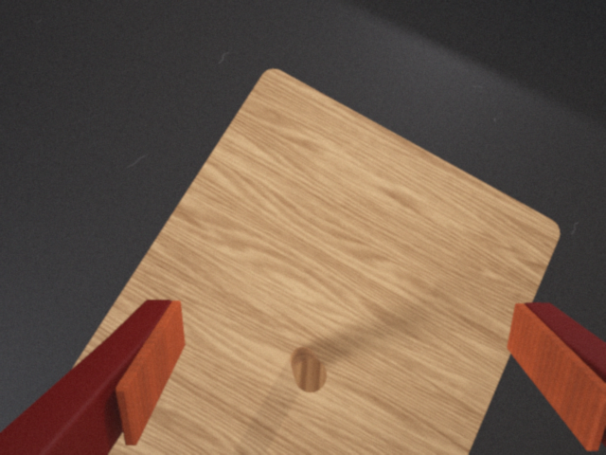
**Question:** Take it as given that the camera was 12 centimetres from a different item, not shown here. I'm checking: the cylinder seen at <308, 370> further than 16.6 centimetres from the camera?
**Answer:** yes

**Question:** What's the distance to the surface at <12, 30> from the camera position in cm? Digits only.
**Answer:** 33.8

